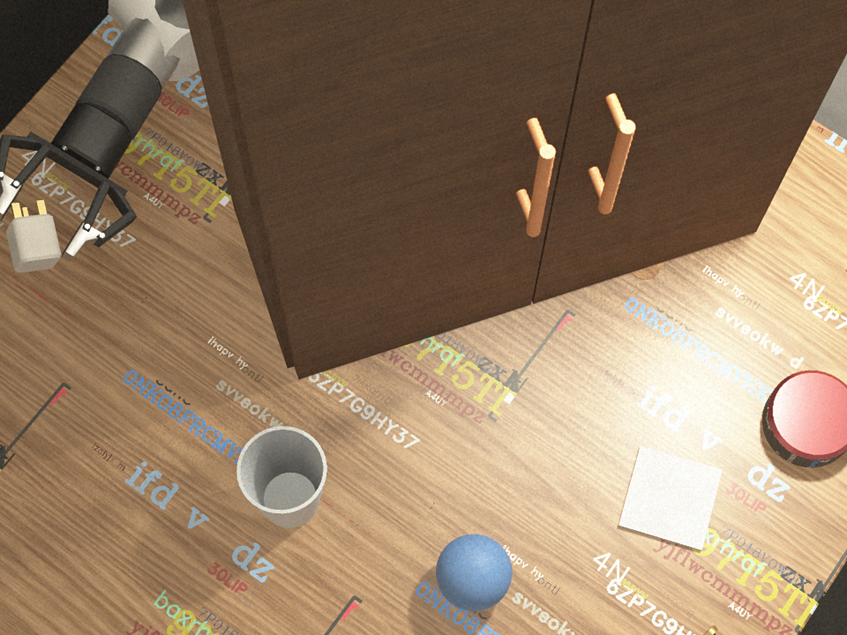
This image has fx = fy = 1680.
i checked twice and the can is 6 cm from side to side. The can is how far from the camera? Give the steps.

Physical size = 6.0 cm, as given
Opposite edges: (776, 387), (845, 450)
Size in the image = √((845 - 776)² + (450 - 387)²) = 93 px
Depth = focal length × physical size / size in the image = 1680 × 6.0 / 93 = 108.4 cm
